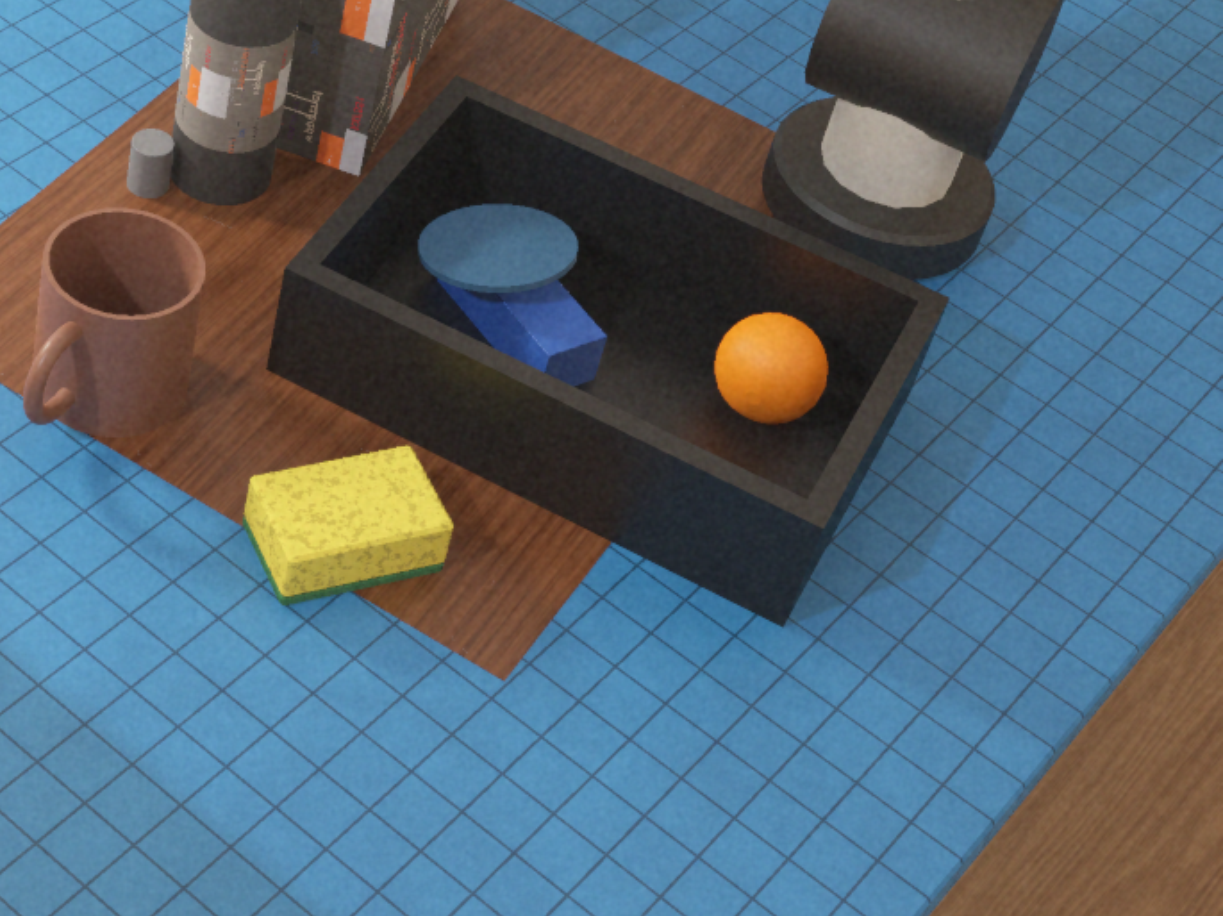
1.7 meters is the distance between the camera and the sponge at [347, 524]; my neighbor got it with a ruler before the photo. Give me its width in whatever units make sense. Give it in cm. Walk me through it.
Distance from the camera: about 170.0 cm (as stated)
Opposite edges: (334, 462), (361, 587)
Size in pixels = sqrt((361 - 334)^2 + (587 - 462)^2) = 128 px
Focal length: about 2560 px
Actual size = distance from the camera * size in pixels / focal length = 170.0 * 128 / 2560 = 8.5 cm
